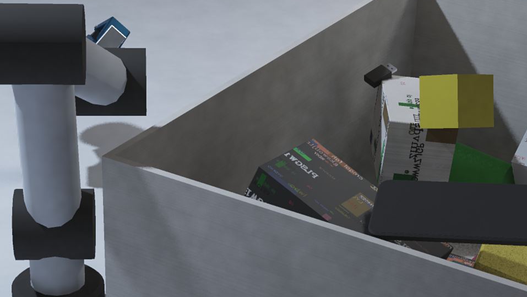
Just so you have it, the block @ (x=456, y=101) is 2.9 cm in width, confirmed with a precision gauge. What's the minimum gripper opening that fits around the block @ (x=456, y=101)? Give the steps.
Physical size = 2.9 cm (as stated)
Answer: 2.9 cm
